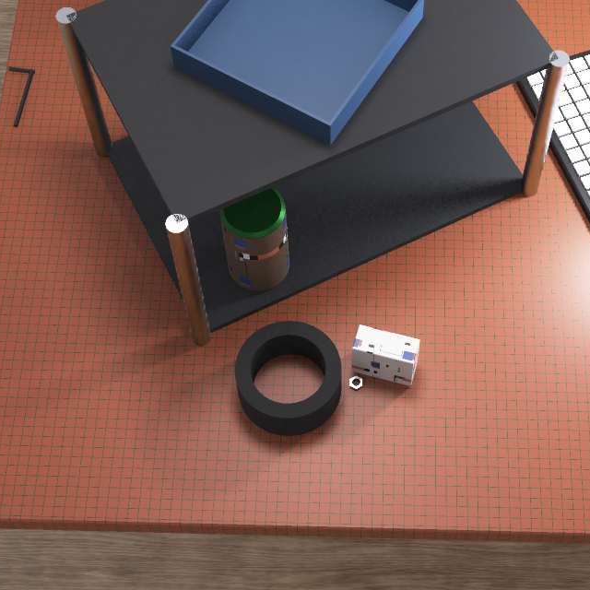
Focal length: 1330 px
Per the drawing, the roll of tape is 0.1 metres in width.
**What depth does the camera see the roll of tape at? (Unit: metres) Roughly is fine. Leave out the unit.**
1.3

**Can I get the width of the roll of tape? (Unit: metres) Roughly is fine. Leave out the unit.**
0.1

